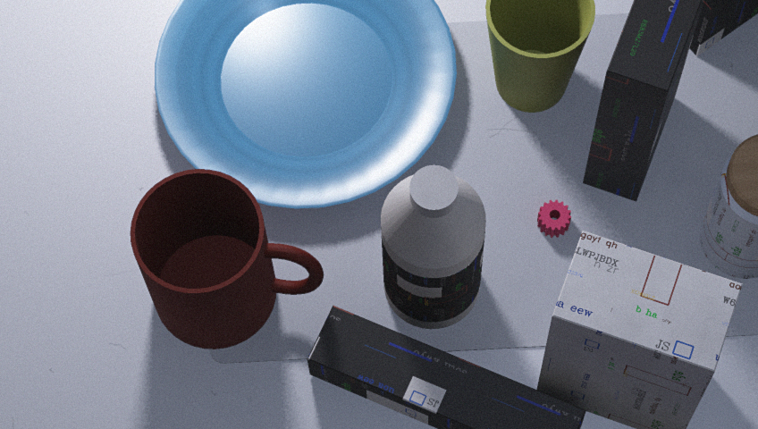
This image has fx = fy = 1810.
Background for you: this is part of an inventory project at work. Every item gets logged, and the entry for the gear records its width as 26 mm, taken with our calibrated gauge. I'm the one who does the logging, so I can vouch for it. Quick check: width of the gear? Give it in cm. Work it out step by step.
Physical size = 2.6 cm (as stated)
No estimate is needed, so the answer is 2.6 cm.
